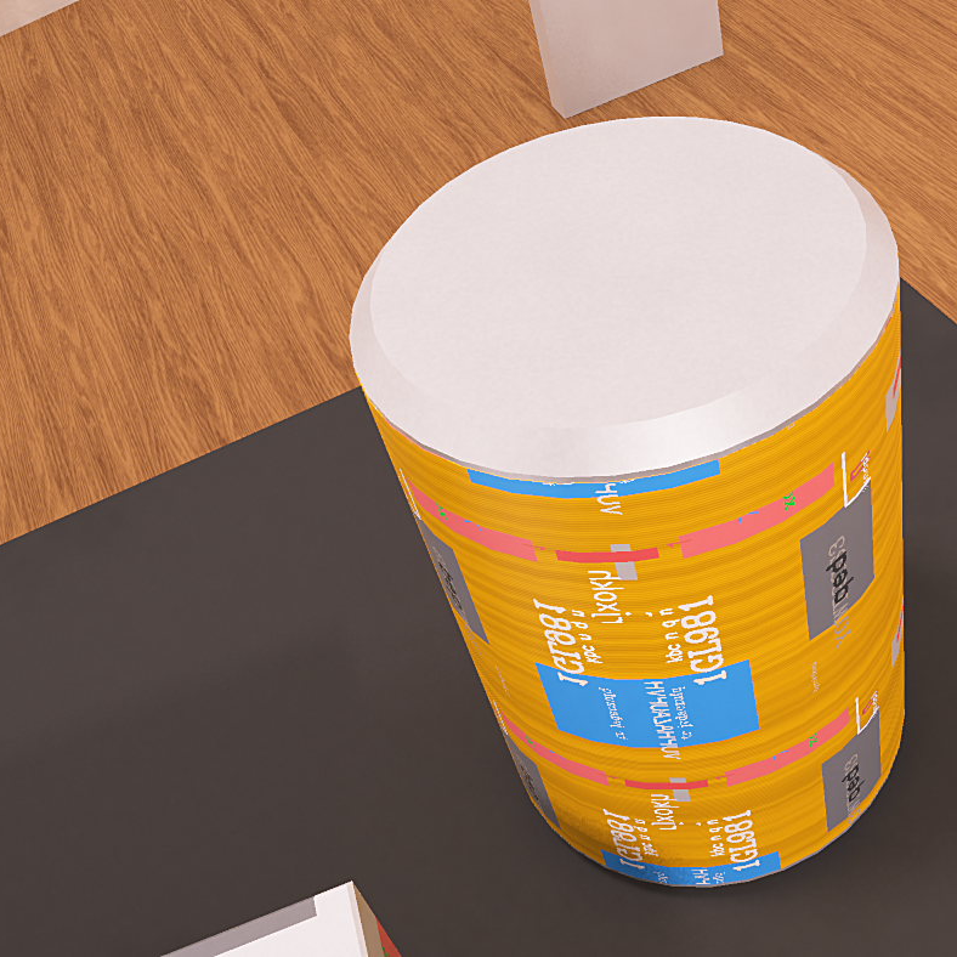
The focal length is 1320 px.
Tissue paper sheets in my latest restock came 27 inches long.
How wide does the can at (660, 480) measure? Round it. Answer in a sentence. That'd be about 3 inches.
